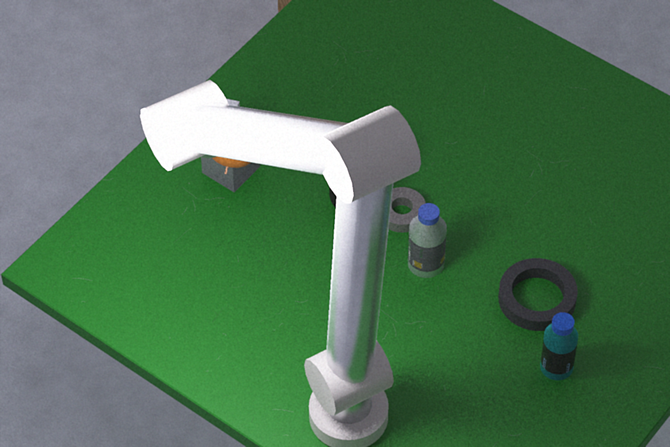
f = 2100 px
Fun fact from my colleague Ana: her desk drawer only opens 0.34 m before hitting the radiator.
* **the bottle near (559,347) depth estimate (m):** 2.89
